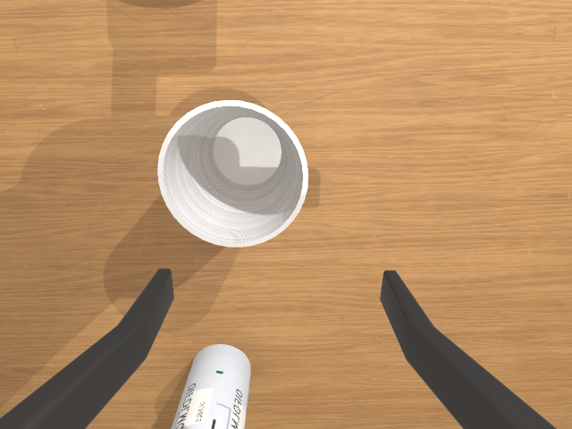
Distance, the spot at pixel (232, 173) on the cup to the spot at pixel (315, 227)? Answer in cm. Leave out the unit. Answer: 8.2
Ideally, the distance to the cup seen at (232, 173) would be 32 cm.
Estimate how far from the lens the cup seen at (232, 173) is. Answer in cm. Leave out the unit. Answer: 29.7
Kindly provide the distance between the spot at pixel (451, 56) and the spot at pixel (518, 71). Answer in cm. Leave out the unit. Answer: 5.2
